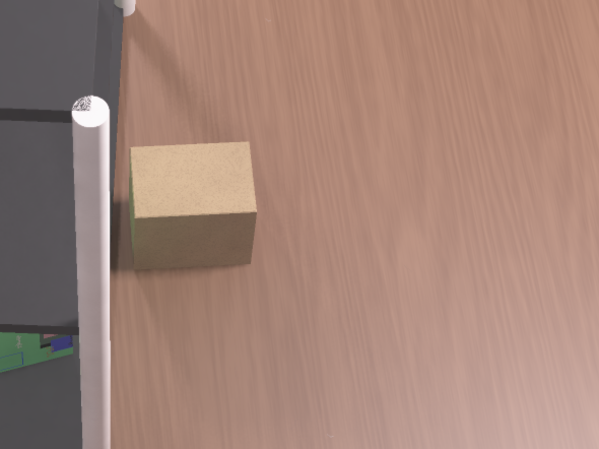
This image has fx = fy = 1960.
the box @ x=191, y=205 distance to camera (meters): 1.52
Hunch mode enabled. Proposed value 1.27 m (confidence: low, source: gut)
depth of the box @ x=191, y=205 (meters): 1.52
